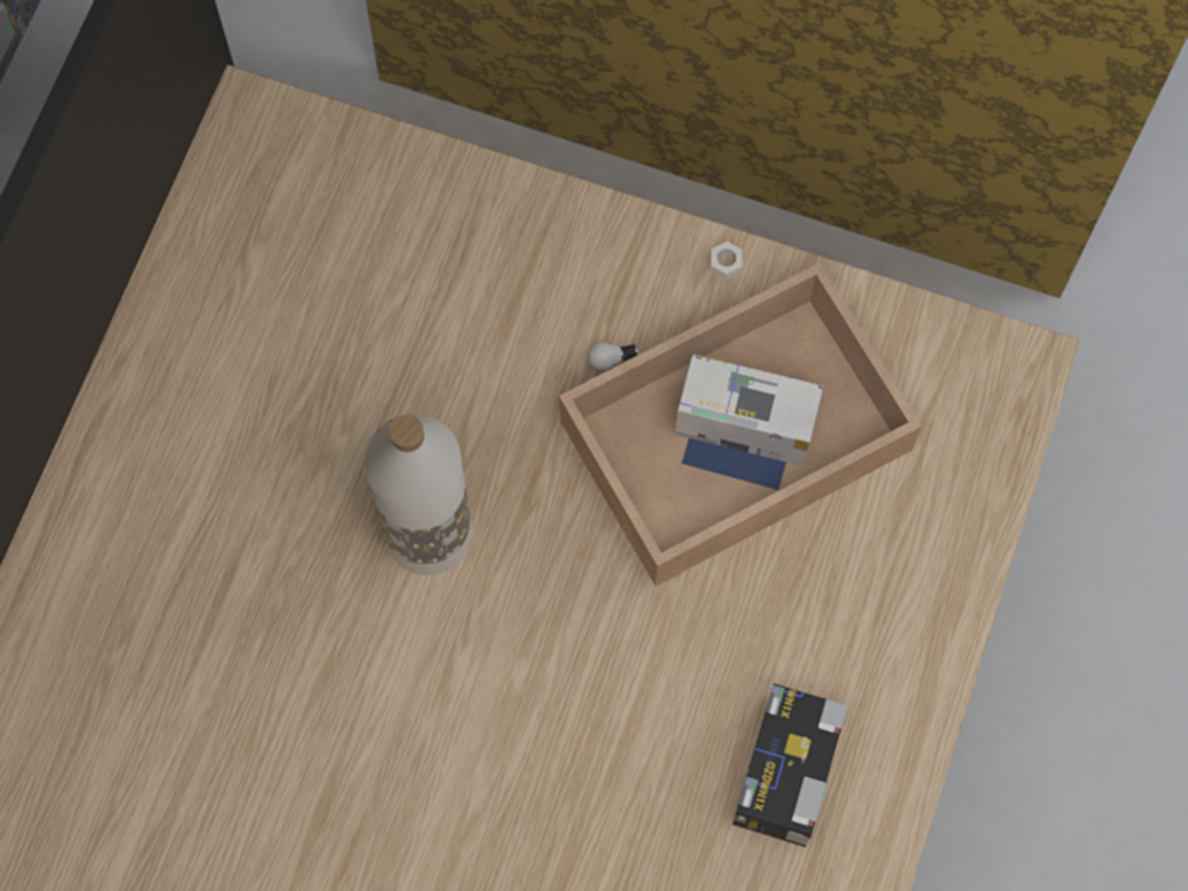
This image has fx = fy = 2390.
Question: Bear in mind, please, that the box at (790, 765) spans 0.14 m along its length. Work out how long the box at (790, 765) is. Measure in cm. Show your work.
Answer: Actual span ≈ 14.0 cm (your figure)
So the length is 14.0 cm.
